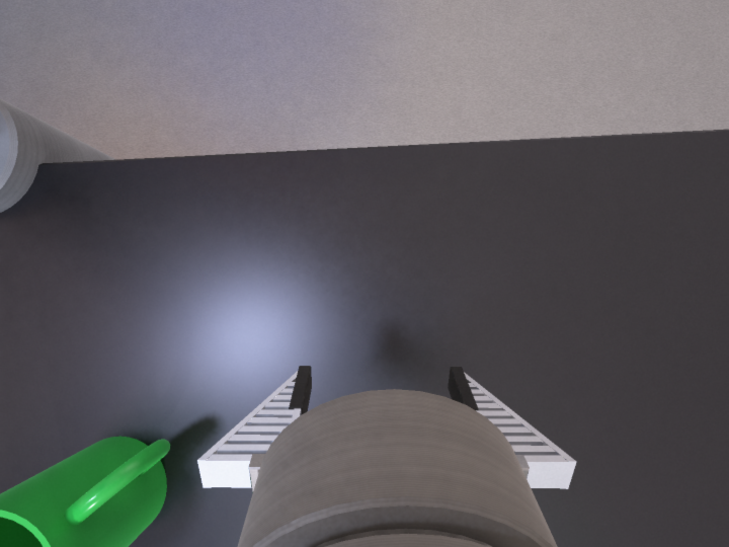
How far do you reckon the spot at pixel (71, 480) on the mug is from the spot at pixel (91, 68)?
1493 mm

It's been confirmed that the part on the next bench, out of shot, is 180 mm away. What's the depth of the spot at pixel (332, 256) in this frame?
268 mm

